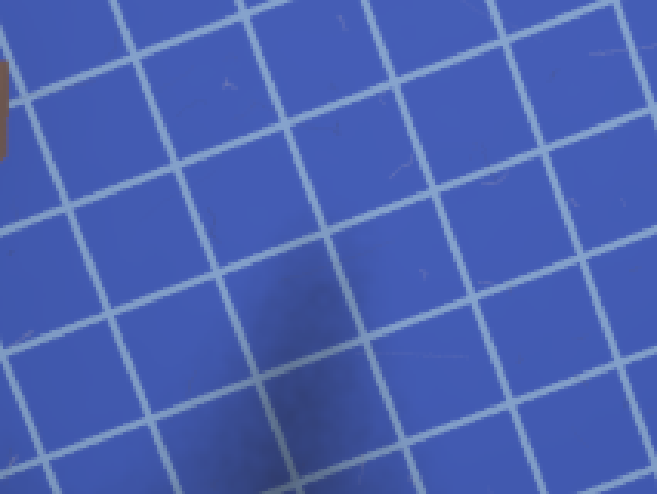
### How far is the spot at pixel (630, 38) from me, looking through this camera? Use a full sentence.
The depth of the spot at pixel (630, 38) is 0.224 metres.

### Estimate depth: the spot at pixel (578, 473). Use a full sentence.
The spot at pixel (578, 473) is at a depth of 0.238 metres.

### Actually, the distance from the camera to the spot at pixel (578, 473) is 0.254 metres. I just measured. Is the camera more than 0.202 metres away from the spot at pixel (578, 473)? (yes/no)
Yes

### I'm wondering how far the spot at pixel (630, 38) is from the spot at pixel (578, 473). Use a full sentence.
Taking depth into account, the spot at pixel (578, 473) and the spot at pixel (630, 38) are 0.095 metres apart.

